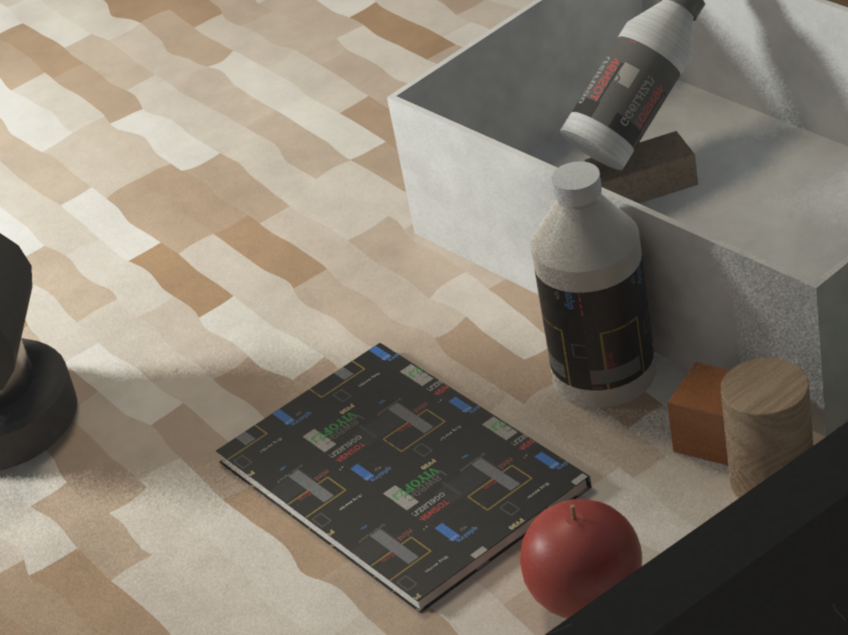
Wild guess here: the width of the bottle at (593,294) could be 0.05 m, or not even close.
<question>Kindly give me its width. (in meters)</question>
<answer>0.07 m</answer>
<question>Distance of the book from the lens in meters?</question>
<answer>1.44 m</answer>
